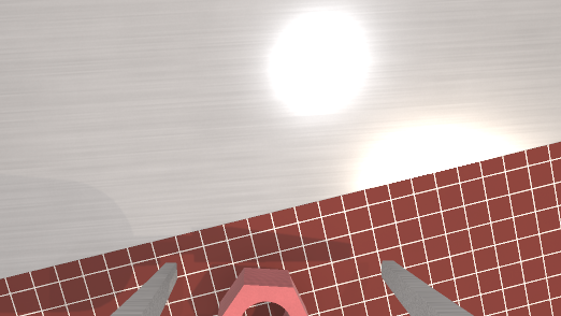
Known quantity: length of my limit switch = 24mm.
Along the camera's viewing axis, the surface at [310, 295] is 160mm out.
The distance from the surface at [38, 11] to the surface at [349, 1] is 148mm.
